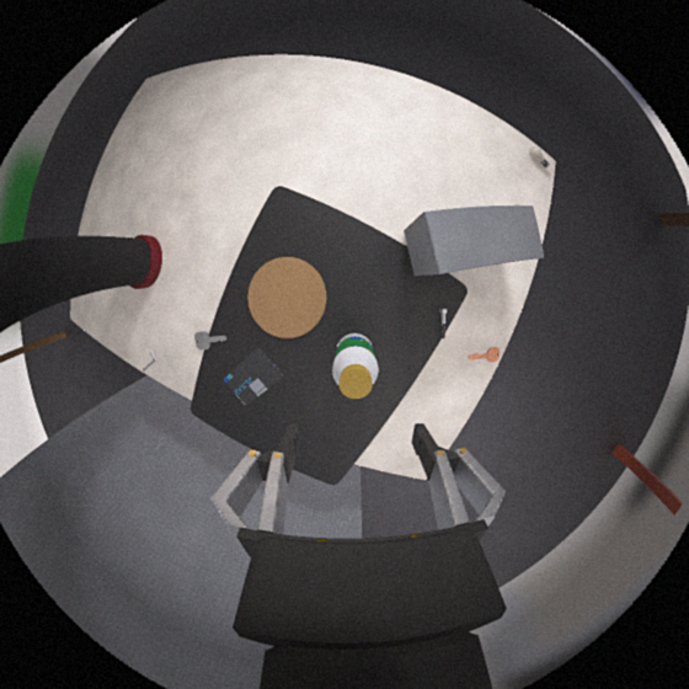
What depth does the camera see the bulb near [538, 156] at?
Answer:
207 mm
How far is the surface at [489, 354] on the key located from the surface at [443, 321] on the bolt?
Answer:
96 mm
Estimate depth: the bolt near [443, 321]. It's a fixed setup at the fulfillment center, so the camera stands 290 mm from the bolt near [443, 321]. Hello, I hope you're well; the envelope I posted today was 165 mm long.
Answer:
290 mm
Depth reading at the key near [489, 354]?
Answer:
306 mm
